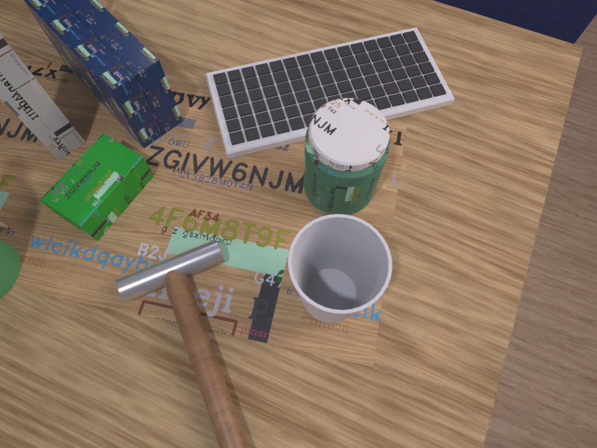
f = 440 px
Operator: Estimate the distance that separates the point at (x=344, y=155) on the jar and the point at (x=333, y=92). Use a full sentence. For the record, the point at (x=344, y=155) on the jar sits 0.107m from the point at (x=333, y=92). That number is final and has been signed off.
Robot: Measured in 3D, the distance from the point at (x=344, y=155) on the jar to the point at (x=333, y=92) is 0.107m.
